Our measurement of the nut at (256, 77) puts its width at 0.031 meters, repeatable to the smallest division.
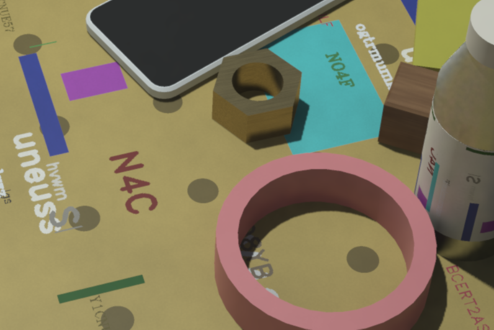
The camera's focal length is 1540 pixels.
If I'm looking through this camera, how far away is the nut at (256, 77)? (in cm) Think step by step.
Actual size = 3.1 cm (as stated)
Opposite edges: (215, 85), (296, 106)
Size in pixels = √((296 - 215)² + (106 - 85)²) = 84 px
Depth = focal length × actual size / size in pixels = 1540 × 3.1 / 84 = 56.8 cm
